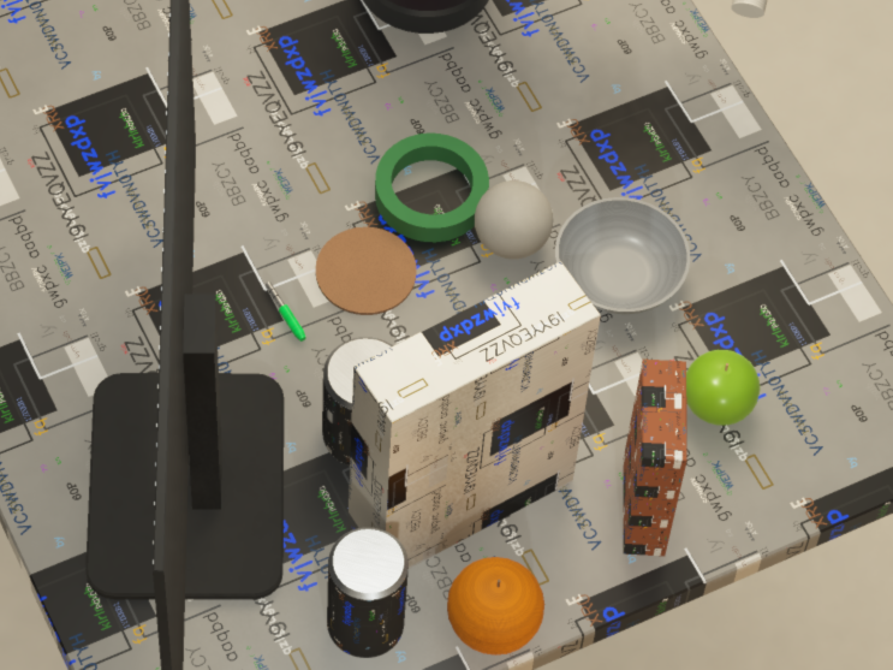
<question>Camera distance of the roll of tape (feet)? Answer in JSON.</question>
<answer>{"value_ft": 9.4}</answer>
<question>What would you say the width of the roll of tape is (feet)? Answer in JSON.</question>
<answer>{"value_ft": 0.3}</answer>
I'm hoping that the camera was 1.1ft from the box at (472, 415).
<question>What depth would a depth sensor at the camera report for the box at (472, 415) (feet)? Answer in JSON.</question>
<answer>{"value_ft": 8.1}</answer>
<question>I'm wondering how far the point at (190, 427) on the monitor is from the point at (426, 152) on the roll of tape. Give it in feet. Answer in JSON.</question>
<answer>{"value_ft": 1.5}</answer>
